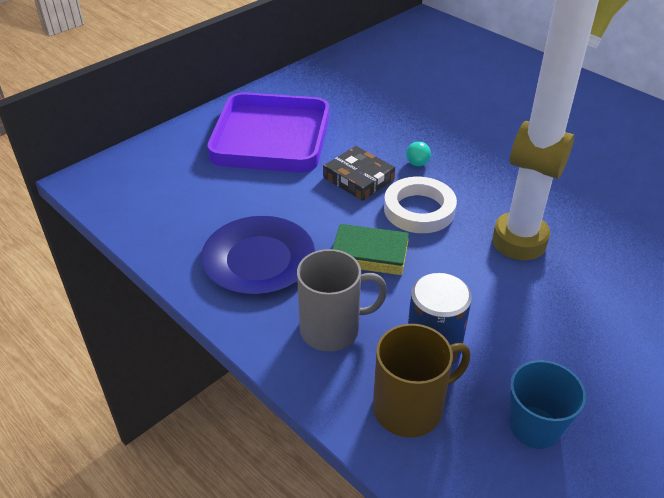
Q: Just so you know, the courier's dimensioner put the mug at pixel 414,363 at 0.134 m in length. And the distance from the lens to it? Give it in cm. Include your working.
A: Real size ≈ 13.4 cm, as given
Endpoints: (385, 429), (435, 330)
Size in the image = √((435 − 385)² + (429 − 330)²) = 111 px
Focal length ≈ 710 px
Distance = focal length × real size ÷ size in the image = 710 × 13.4 ÷ 111 = 85.7 cm
